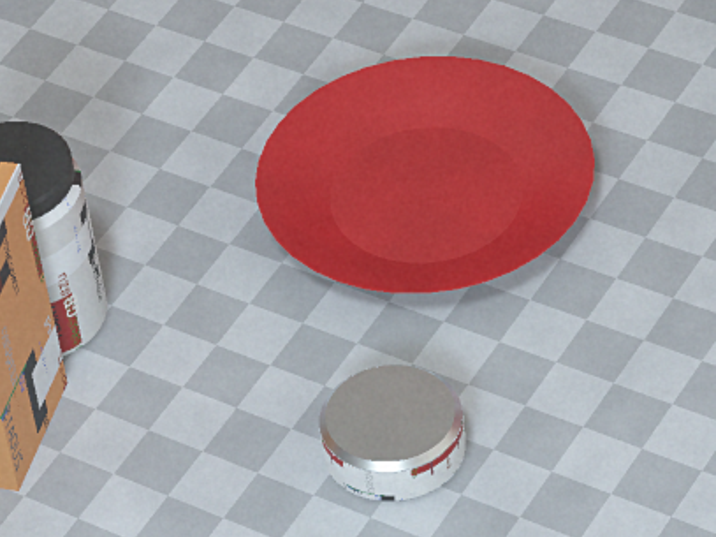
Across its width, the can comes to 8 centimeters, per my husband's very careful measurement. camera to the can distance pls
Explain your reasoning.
True span ≈ 8.0 cm (your figure)
Edge pixels: (323, 443), (462, 423)
Span in pixels = sqrt((462 - 323)^2 + (443 - 423)^2) = 140 px
Focal length ≈ 3580 px
Distance = focal length * true span / span in pixels = 3580 * 8.0 / 140 = 204.6 cm
